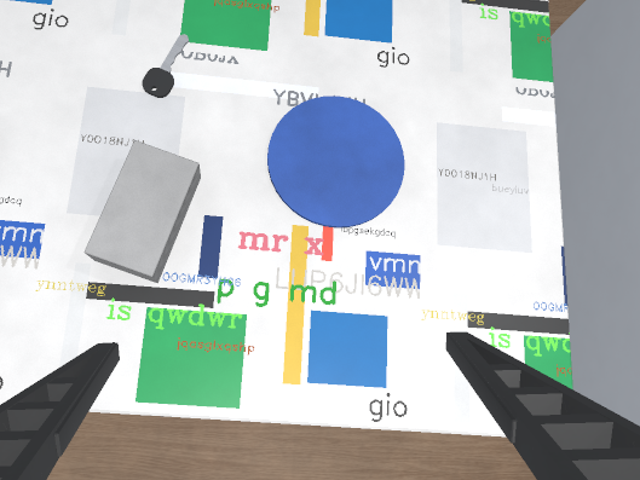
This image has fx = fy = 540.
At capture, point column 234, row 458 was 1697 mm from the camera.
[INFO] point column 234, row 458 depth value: 1697 mm.
